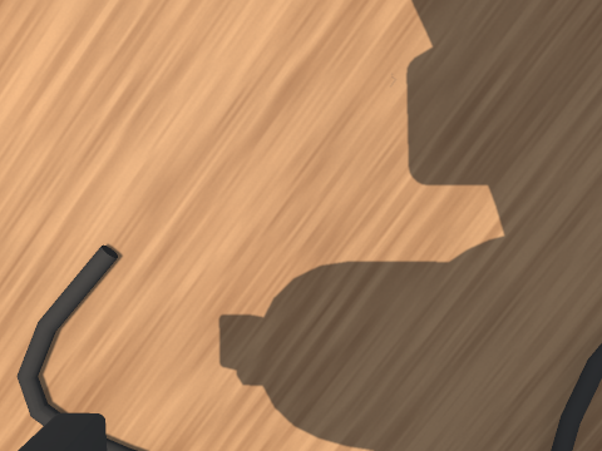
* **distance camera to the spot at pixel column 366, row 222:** 200 millimeters
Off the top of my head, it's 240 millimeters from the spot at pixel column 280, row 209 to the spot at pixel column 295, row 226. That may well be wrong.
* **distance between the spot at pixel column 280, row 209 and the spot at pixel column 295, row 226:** 7 millimeters
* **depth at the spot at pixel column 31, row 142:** 202 millimeters
